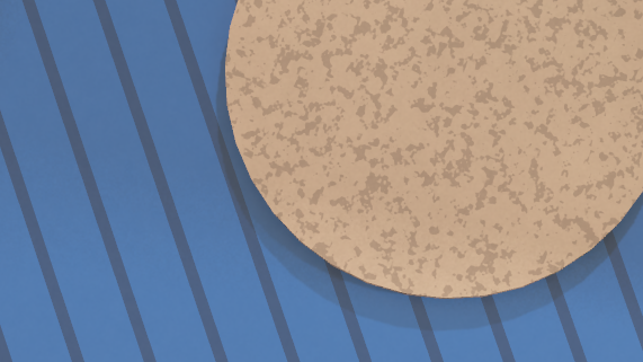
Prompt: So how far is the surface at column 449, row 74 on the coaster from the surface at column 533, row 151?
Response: about 0.022 m

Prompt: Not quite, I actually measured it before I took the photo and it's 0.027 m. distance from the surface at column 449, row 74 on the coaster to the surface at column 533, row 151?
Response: 0.027 m

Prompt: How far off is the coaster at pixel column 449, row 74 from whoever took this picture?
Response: about 0.649 m

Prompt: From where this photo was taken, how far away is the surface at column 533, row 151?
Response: about 0.647 m

